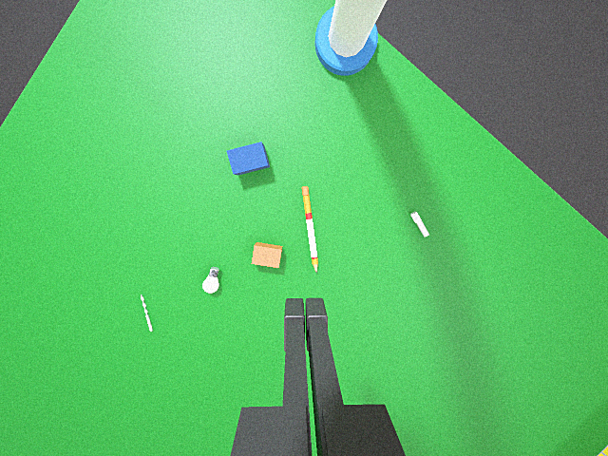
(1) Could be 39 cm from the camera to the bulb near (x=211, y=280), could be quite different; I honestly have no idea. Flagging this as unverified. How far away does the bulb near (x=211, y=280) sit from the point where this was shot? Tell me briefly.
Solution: The distance from the camera to the bulb near (x=211, y=280) is 44.6 cm.
